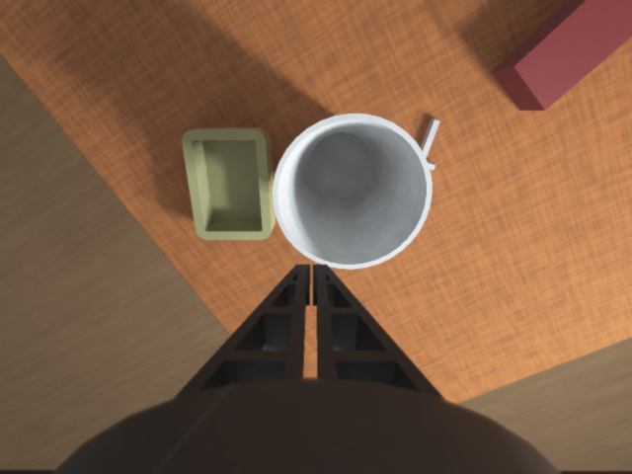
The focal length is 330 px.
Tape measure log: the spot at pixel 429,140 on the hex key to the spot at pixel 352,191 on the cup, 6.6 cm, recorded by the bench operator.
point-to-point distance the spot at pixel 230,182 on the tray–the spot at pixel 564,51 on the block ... 23.2 cm
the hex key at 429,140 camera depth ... 23.5 cm
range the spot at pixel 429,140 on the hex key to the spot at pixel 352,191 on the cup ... 6.6 cm
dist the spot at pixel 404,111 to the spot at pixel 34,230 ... 127.1 cm
